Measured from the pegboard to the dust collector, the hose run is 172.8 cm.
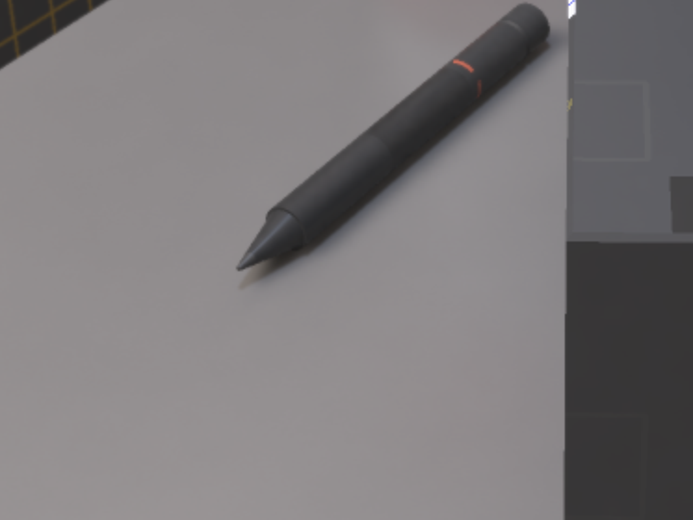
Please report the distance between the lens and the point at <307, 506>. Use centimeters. 36.5 cm
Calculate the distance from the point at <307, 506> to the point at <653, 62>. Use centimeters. 9.3 cm
